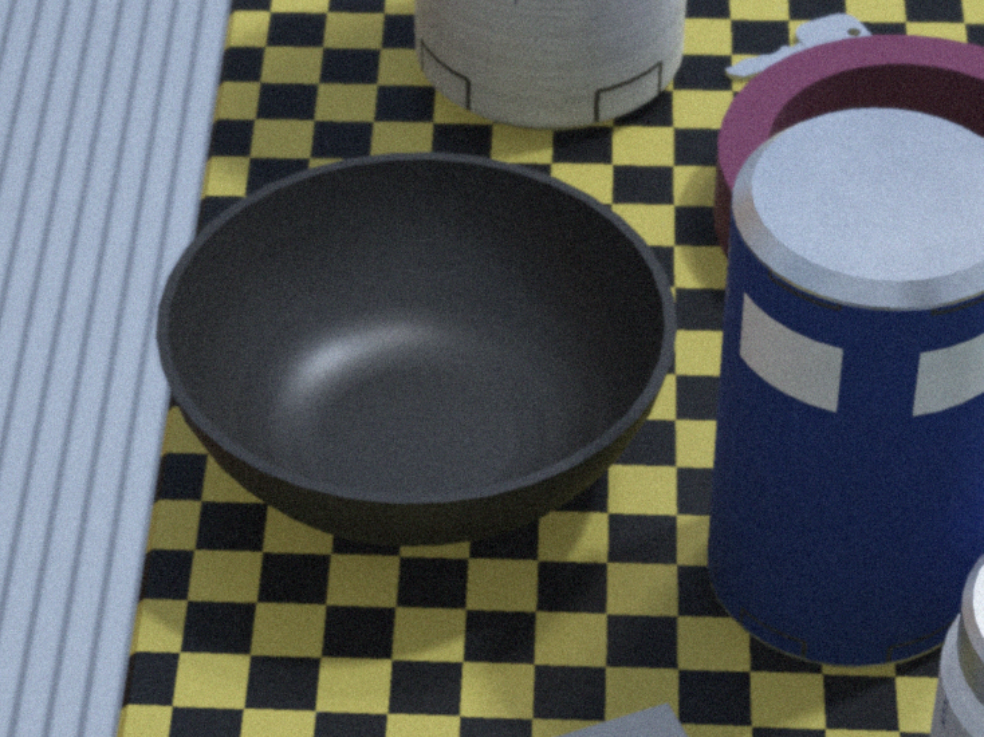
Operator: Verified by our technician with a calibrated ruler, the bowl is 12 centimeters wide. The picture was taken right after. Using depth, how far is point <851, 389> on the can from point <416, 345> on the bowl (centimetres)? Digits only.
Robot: 16.5
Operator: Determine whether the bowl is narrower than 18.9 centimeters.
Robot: Yes.
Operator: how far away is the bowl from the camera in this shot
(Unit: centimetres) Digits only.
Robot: 80.9
